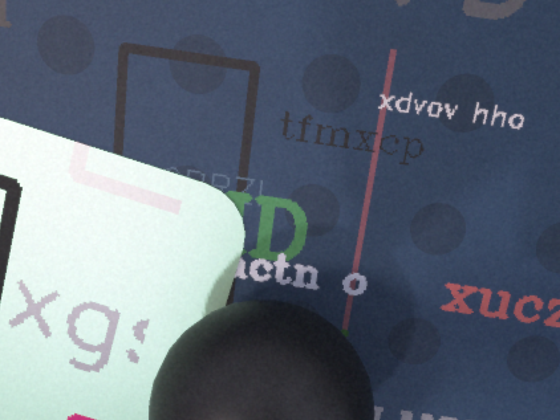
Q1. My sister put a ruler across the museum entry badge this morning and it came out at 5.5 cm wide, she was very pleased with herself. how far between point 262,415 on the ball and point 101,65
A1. 7.4 cm

